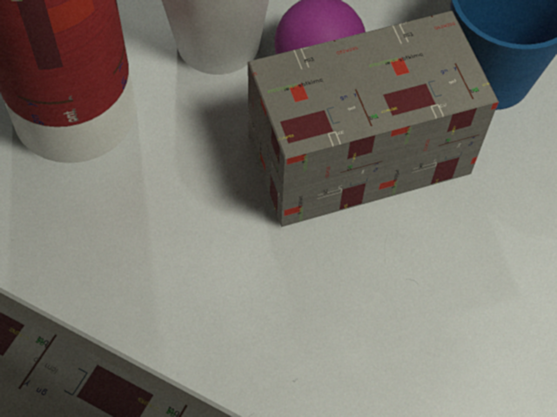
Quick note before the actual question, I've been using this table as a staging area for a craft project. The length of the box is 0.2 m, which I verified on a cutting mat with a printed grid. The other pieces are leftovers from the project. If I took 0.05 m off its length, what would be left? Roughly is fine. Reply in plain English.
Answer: That comes to 0.15 m.
